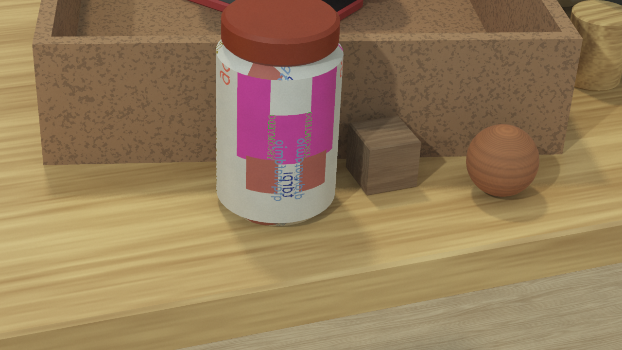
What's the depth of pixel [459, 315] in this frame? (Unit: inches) Around 78.9 inches
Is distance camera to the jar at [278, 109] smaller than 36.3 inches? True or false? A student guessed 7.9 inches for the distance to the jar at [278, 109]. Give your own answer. True
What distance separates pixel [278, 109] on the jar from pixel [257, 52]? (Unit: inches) Around 1.2 inches
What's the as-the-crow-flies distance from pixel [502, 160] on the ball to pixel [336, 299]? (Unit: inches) Around 4.7 inches
